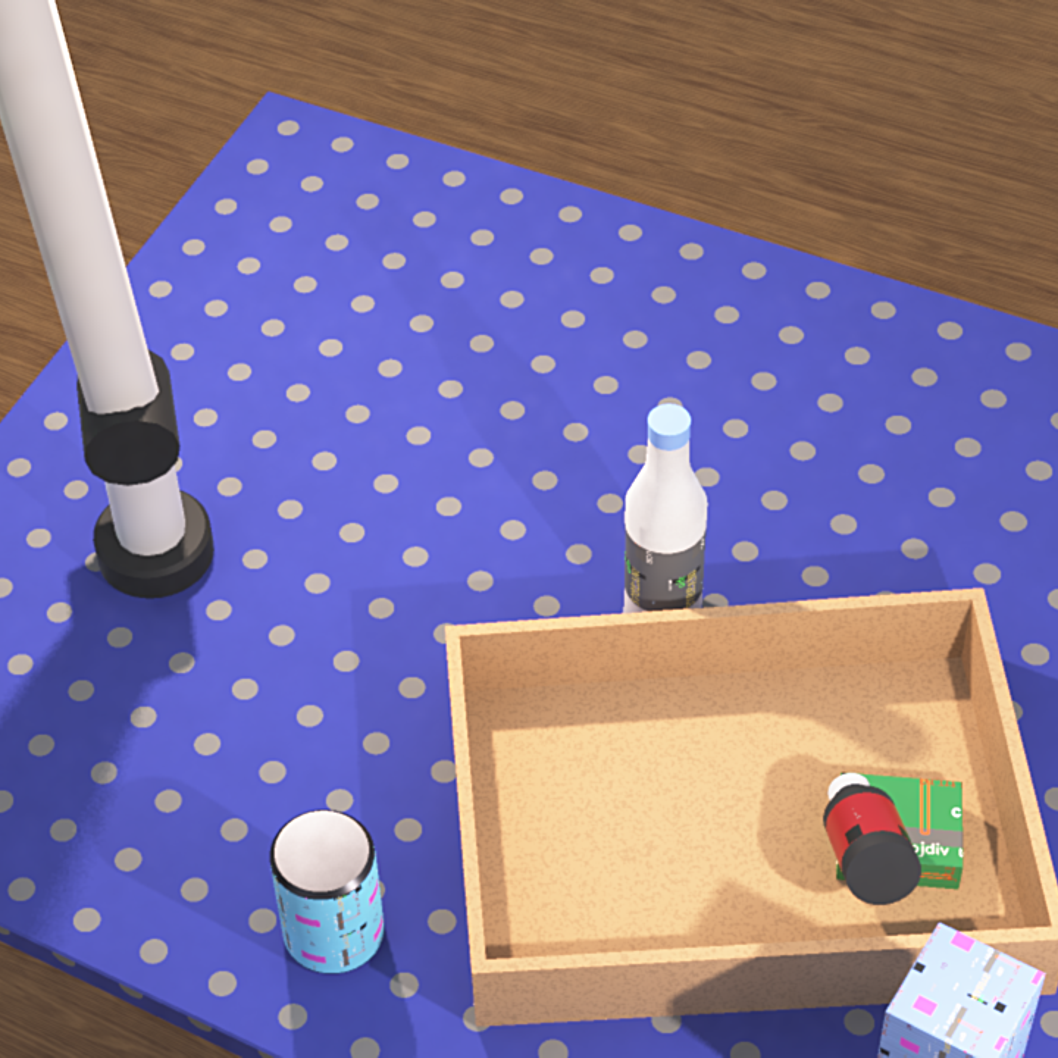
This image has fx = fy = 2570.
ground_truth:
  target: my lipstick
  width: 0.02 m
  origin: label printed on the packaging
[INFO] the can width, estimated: 0.07 m
